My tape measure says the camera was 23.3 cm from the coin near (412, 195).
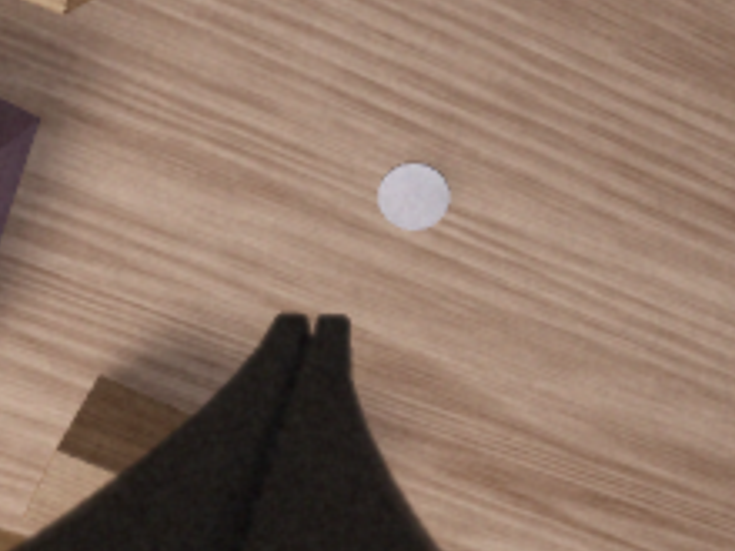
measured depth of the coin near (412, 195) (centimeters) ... 23.3
